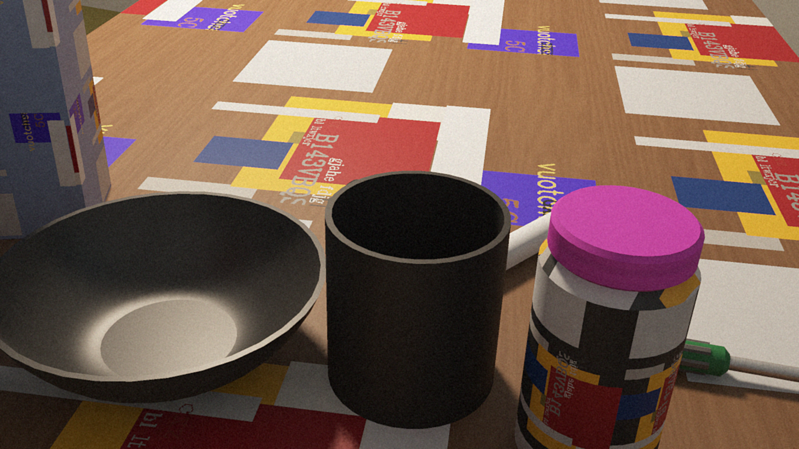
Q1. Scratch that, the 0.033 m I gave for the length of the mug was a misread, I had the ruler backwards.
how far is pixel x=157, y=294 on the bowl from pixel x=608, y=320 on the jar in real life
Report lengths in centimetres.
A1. 25.9 cm

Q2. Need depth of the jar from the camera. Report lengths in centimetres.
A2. 29.7 cm

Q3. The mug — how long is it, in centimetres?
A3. 12.1 cm

